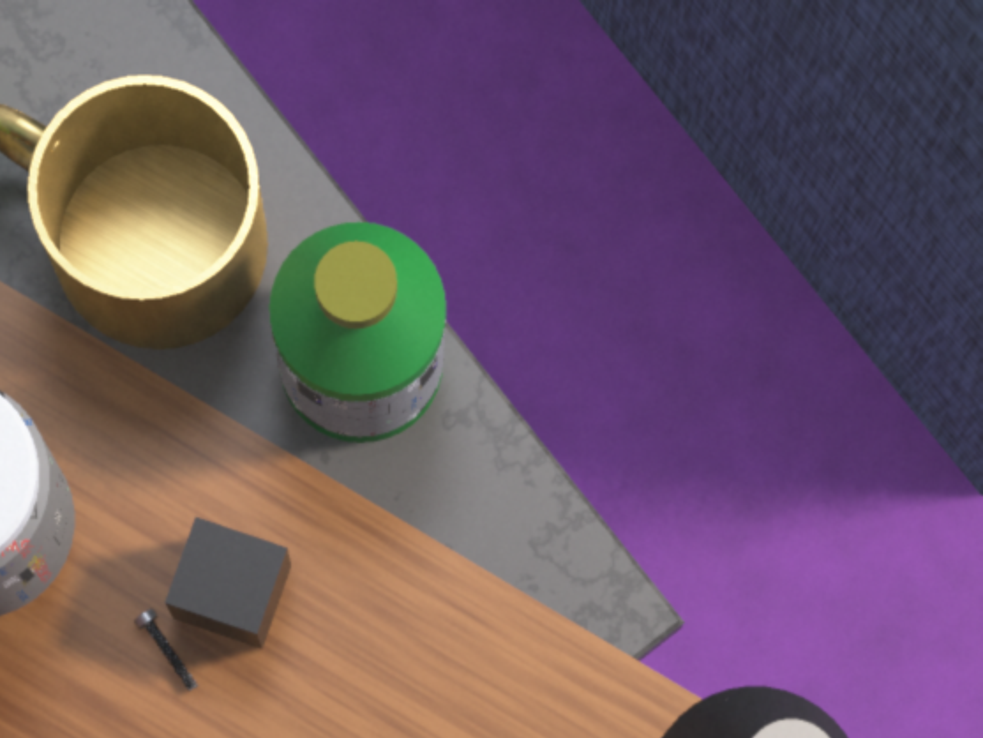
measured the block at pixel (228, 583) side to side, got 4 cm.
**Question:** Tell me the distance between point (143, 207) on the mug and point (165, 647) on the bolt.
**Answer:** Roughly 18 cm.

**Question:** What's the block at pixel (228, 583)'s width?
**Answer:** 4 cm.

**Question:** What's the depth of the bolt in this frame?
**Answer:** Roughly 139 cm.

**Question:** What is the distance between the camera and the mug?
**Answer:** Roughly 142 cm.

